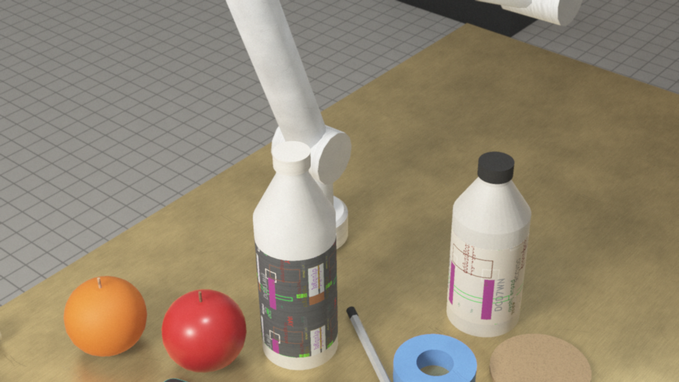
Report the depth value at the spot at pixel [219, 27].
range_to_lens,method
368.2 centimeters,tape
The distance between the lens and the spot at pixel [219, 27] is 368.2 centimeters.
